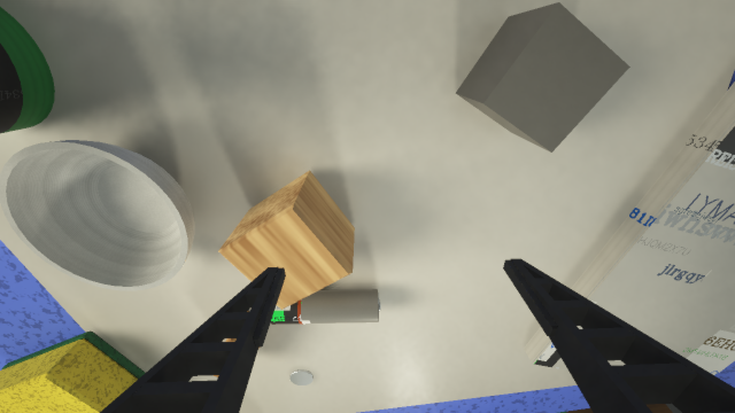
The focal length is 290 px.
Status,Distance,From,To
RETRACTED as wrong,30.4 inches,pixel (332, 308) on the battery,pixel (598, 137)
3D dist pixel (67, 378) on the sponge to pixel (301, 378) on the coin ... 6.1 inches
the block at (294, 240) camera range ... 5.1 inches
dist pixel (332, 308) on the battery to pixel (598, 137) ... 7.1 inches
